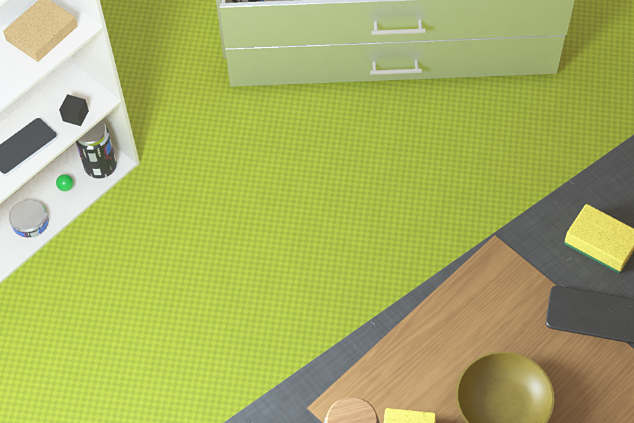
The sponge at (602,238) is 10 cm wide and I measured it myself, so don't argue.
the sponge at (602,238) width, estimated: 10 cm
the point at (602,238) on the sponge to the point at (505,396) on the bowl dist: 29 cm
